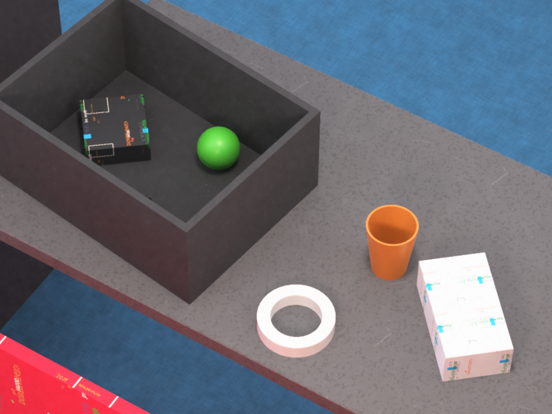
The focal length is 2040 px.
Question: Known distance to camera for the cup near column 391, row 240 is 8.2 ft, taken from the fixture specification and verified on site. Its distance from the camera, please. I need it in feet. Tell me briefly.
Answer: Measured from the camera, the cup near column 391, row 240 is 8.2 ft away.

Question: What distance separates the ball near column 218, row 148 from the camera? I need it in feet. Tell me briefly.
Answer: The camera sees the ball near column 218, row 148 at a depth of 8.4 ft.

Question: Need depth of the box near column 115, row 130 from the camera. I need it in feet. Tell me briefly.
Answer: Measured from the camera, the box near column 115, row 130 is 8.5 ft away.

